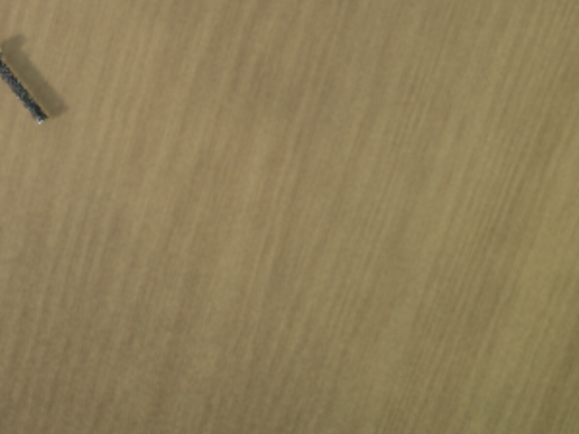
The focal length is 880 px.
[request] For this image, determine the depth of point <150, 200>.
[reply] 21.9 cm
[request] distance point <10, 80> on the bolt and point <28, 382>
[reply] 7.6 cm
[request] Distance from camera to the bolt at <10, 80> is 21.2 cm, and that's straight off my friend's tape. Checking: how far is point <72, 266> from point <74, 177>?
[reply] 2.2 cm
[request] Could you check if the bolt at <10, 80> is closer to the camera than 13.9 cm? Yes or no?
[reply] no
